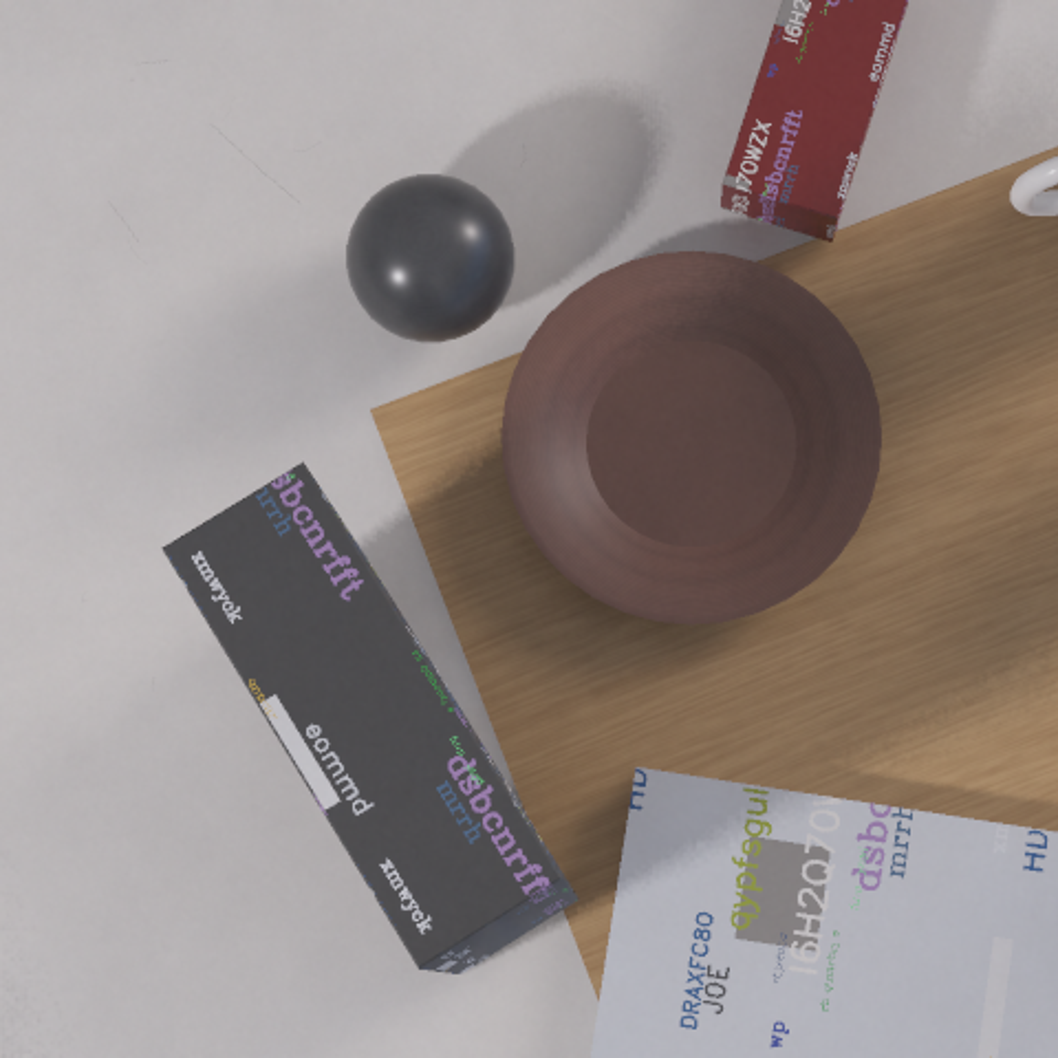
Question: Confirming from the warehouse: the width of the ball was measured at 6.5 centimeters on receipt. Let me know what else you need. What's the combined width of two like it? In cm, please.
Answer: Going by the figure you gave, it's 13 centimeters.

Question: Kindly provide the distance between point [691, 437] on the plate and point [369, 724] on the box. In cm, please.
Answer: Straight line: 26.2 centimeters.

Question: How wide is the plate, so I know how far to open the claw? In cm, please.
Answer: 15 centimeters

